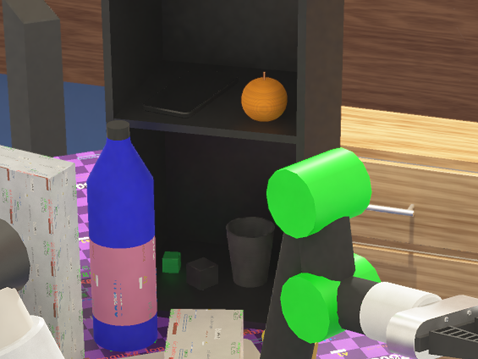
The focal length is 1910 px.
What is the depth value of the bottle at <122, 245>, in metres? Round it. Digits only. 2.5
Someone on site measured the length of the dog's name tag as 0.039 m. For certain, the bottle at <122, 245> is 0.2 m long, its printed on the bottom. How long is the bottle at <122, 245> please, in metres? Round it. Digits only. 0.2
